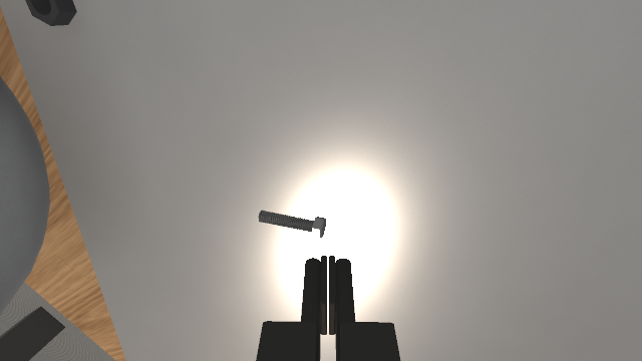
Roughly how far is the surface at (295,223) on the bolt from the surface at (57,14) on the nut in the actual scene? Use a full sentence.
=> The surface at (295,223) on the bolt and the surface at (57,14) on the nut are 0.109 metres apart.
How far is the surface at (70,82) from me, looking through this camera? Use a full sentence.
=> Seen from the camera, the surface at (70,82) lies at a depth of 0.128 metres.
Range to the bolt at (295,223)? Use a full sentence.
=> Relative to the camera, the bolt at (295,223) sits at a depth of 0.124 metres.
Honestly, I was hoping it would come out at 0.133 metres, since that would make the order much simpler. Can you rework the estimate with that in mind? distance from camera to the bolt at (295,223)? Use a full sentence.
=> The bolt at (295,223) sits 0.124 metres from the camera.
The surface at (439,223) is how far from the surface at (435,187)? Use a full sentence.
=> The 3D distance between the surface at (435,187) and the surface at (439,223) comes to 0.015 metres.
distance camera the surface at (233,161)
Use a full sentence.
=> Seen from the camera, the surface at (233,161) lies at a depth of 0.125 metres.
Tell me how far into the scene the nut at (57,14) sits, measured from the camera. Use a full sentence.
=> The range from the camera to the nut at (57,14) is 0.107 metres.
